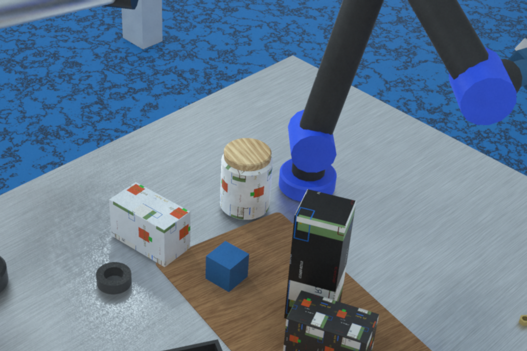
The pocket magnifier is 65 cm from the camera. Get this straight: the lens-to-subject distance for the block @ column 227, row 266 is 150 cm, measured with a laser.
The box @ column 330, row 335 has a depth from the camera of 135 cm.
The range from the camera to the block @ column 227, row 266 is 150 cm.
